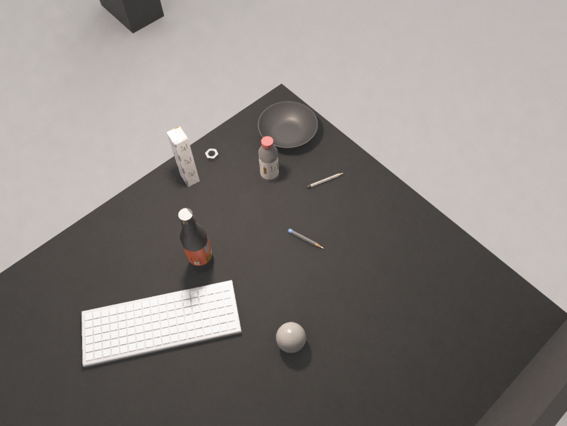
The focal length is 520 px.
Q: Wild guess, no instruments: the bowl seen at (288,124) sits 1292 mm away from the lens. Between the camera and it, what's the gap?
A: About 1506 mm
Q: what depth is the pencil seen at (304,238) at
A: About 1309 mm
